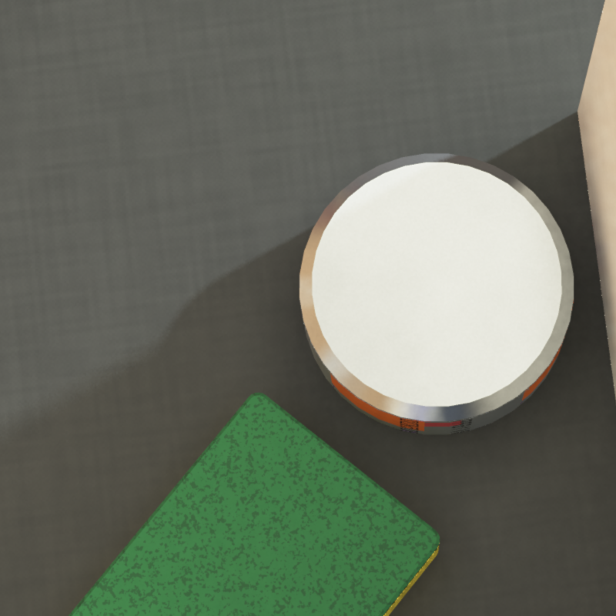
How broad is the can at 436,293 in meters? 0.084
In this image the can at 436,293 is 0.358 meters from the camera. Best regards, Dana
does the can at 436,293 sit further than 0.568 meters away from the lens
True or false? false
